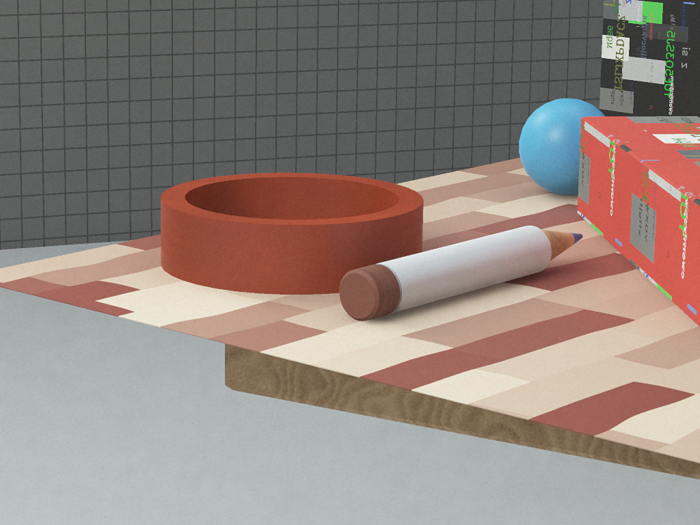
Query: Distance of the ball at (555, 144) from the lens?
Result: 909 mm
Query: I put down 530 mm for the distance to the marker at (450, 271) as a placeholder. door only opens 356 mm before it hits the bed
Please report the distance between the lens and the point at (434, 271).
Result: 738 mm
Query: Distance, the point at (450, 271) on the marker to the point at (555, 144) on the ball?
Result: 180 mm
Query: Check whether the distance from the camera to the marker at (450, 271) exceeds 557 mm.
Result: yes
